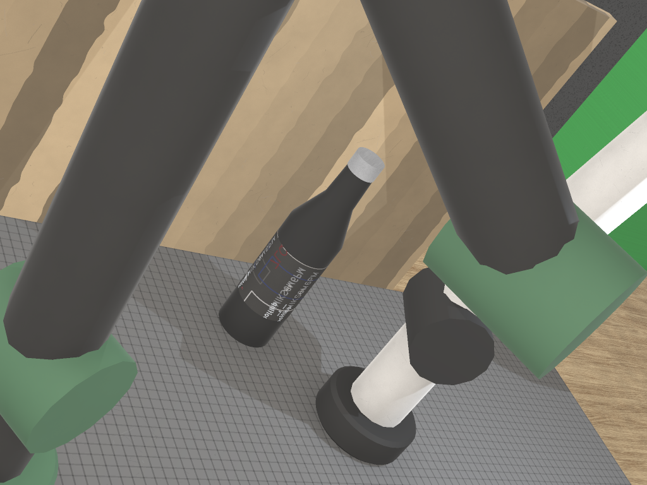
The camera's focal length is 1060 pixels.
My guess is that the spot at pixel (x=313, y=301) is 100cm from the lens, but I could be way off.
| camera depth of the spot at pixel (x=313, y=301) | 118.9cm. |
